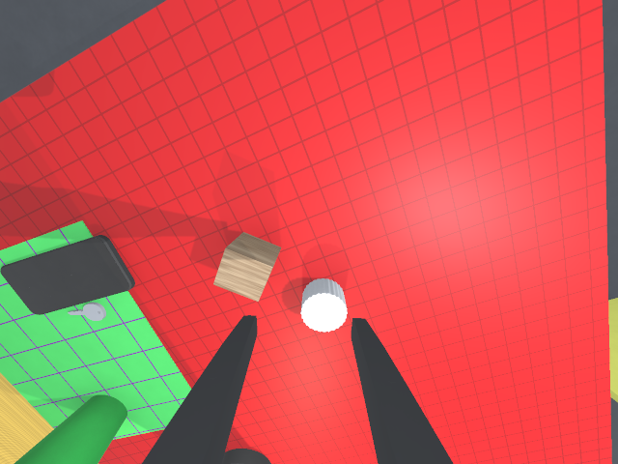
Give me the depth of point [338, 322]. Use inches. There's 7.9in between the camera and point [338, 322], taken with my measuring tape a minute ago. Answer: 7.9
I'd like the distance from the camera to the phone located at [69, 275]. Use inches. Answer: 8.6
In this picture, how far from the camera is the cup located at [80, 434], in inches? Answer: 9.3
